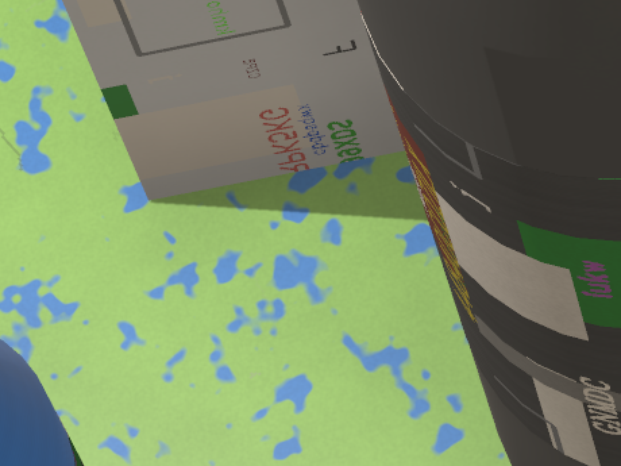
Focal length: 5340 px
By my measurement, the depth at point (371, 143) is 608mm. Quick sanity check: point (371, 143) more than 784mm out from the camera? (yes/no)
No

